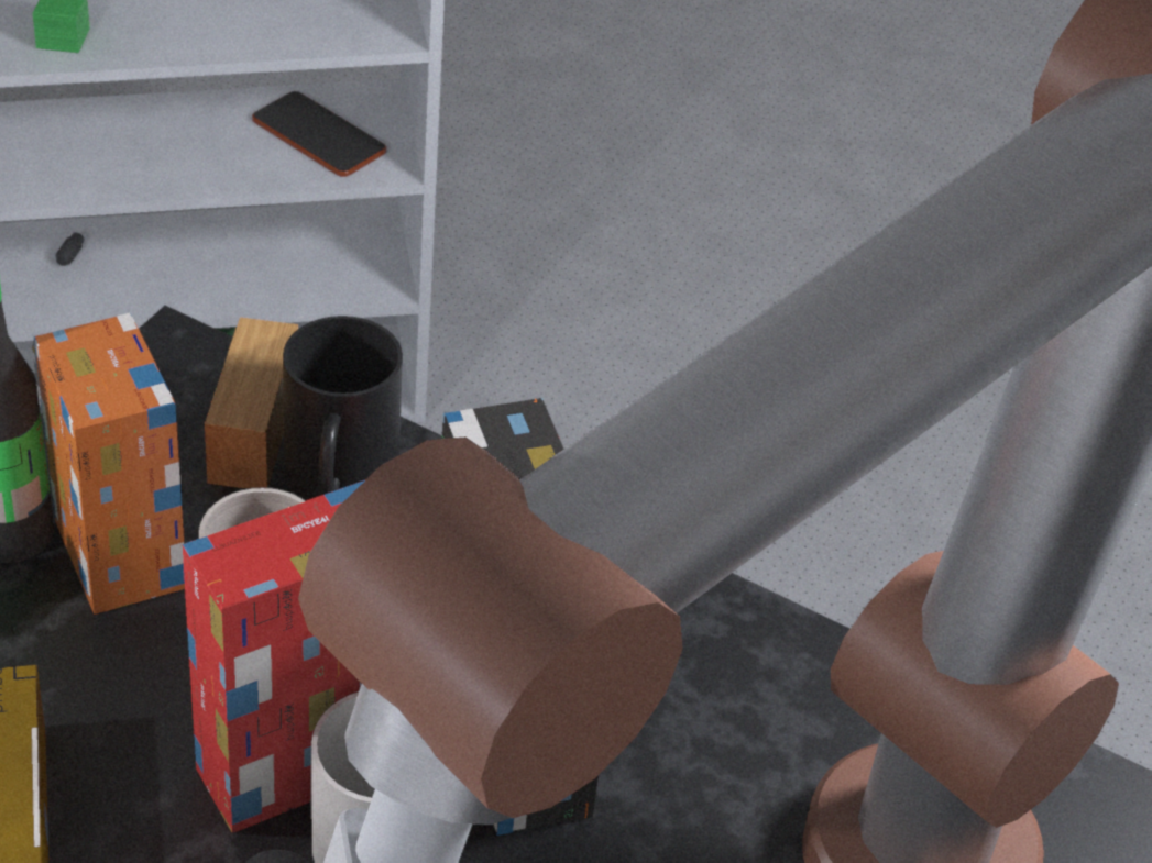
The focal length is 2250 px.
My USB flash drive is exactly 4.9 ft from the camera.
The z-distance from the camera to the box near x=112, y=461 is 4.7 ft.
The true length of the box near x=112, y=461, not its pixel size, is 0.6 ft.
